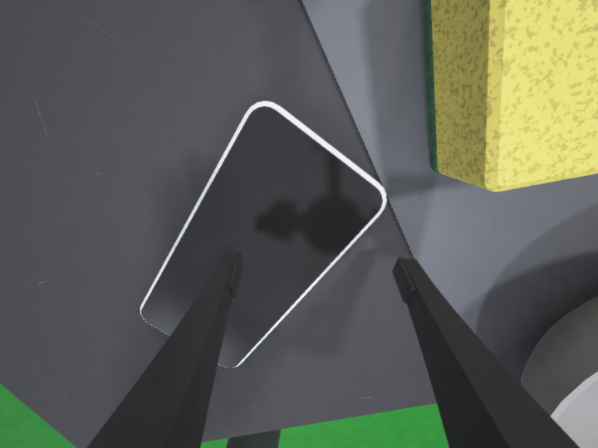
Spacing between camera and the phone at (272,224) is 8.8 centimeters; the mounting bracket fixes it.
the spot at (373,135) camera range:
7.8 centimeters
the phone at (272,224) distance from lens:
8.8 centimeters
